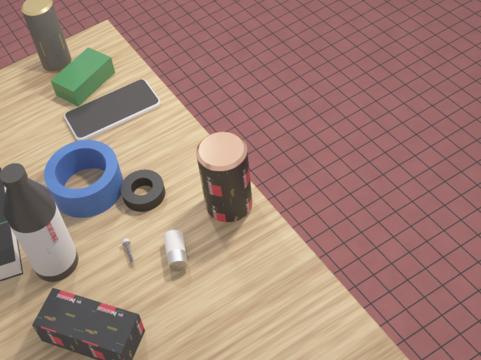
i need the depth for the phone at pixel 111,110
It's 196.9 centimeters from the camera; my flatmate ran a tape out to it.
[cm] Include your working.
Distance ≈ 196.9 cm (from the question)
Answer: 196.9 cm
